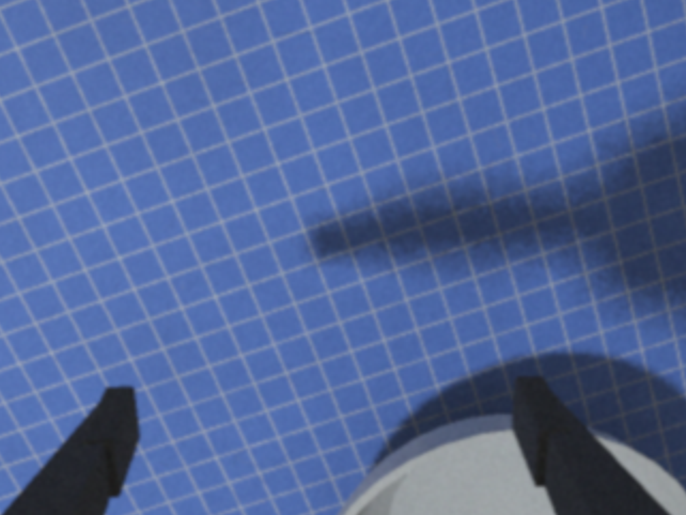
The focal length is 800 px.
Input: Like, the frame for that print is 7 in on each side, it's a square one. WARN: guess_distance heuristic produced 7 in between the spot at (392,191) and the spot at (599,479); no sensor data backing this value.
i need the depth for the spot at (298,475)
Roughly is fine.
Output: 11 in
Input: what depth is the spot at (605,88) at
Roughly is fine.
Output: 9 in
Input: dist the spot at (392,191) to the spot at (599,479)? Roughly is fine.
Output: 5 in
